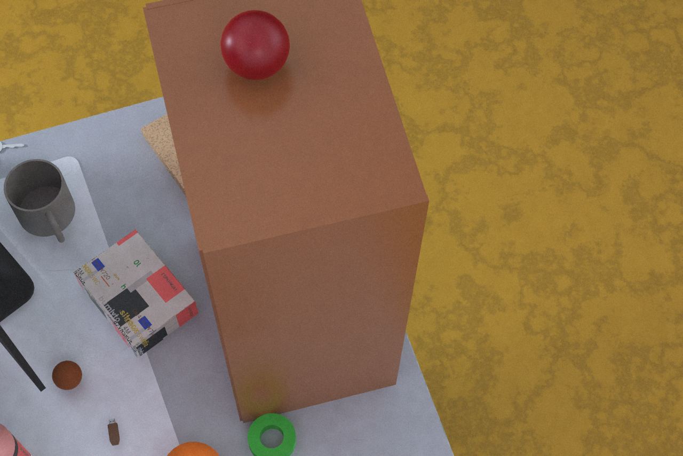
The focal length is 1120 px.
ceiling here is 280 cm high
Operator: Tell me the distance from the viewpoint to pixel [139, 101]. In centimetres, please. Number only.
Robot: 247.9
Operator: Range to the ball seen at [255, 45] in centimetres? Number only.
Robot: 104.8
